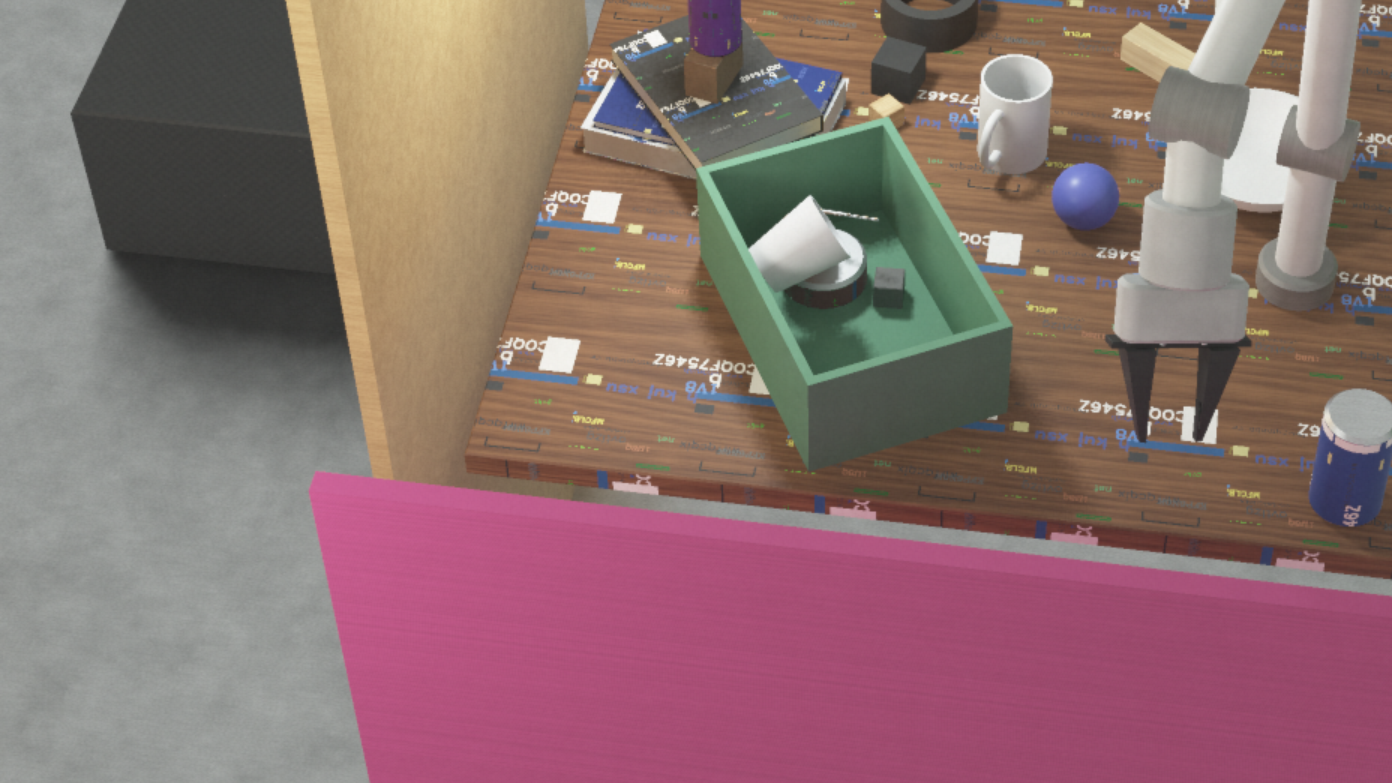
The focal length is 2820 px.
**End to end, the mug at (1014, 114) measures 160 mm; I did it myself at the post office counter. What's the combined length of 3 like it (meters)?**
That comes to 0.48 m.

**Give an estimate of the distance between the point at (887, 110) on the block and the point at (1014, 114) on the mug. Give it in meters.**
The vector from the point at (887, 110) on the block to the point at (1014, 114) on the mug has a length of 0.2 m.

